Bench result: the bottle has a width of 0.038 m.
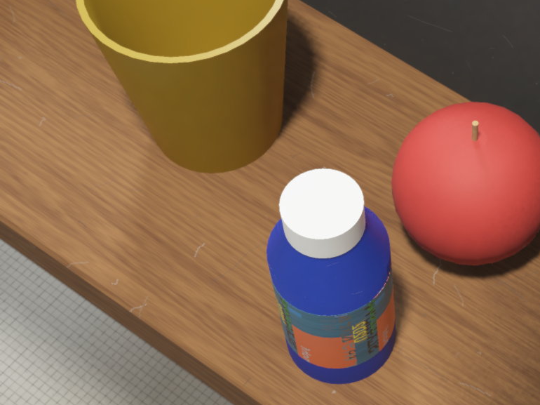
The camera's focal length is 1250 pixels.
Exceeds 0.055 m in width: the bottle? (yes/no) no
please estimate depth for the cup 0.433 m
